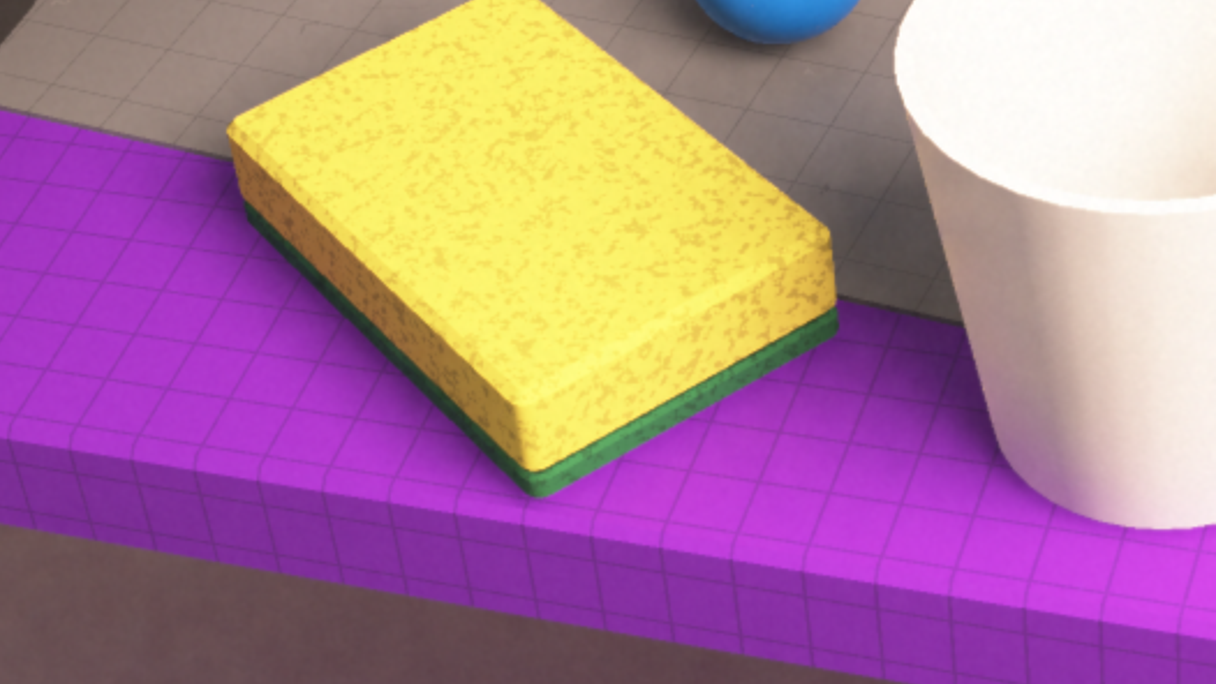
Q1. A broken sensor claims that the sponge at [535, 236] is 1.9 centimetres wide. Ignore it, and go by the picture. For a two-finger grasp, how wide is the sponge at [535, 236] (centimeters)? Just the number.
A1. 7.3

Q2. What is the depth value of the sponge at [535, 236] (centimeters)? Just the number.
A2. 63.9

